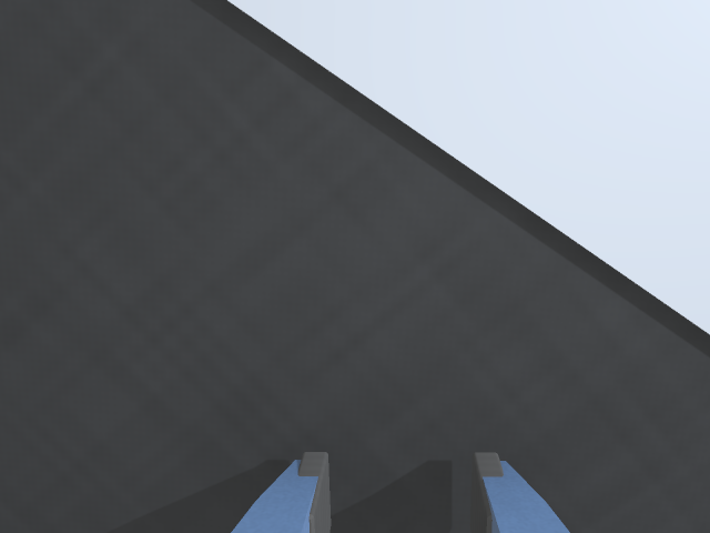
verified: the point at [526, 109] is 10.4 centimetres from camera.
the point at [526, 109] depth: 10.4 centimetres
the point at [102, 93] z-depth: 11.5 centimetres
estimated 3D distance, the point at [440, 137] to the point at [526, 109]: 1.8 centimetres
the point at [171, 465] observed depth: 13.3 centimetres
